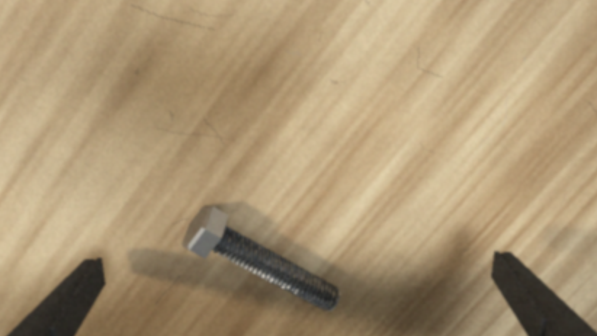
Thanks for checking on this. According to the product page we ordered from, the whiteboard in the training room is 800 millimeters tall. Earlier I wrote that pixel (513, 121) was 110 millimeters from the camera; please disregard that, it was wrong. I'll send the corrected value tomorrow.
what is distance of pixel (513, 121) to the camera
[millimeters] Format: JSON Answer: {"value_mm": 147}
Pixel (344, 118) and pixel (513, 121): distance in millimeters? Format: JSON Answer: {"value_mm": 50}
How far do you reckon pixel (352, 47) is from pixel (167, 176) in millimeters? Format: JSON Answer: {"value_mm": 59}
